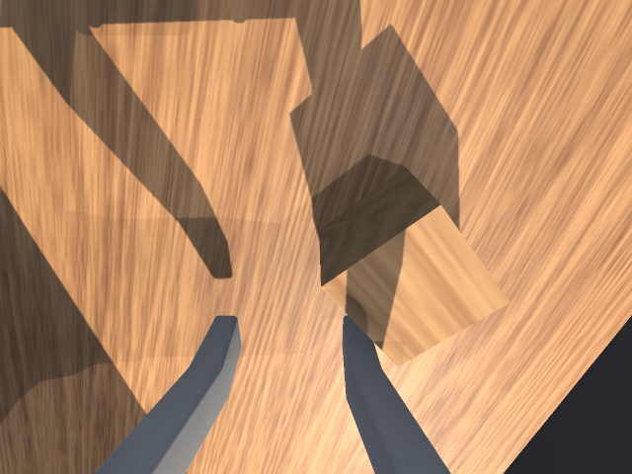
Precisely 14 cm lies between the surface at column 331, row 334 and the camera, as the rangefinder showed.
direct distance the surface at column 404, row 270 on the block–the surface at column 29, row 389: 17 cm
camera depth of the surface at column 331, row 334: 14 cm
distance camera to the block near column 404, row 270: 9 cm
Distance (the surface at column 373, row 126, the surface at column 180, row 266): 8 cm
